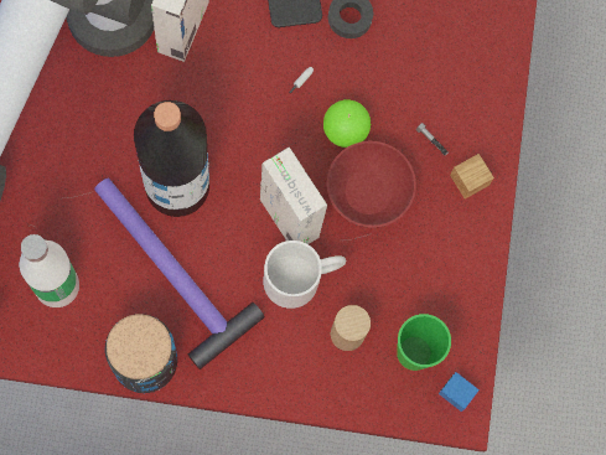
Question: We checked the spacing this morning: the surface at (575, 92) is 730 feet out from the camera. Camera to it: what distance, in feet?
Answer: I think there's been a mix-up: it looks like 8.9 feet, not 730 feet.

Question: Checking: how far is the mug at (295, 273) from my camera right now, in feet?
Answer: Depth: 6.4 feet.

